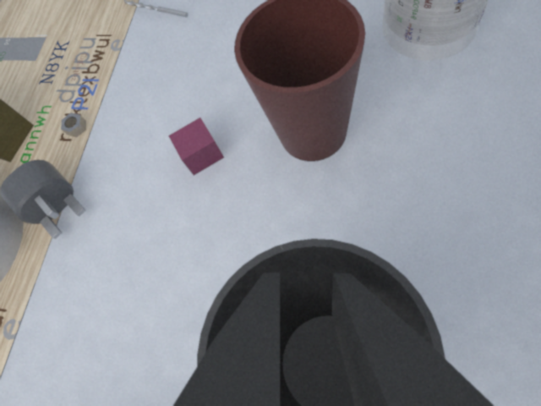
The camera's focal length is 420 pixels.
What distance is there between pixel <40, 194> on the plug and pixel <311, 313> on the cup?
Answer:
196 mm
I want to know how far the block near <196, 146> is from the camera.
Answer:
279 mm
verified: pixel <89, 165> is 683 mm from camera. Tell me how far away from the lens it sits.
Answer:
683 mm
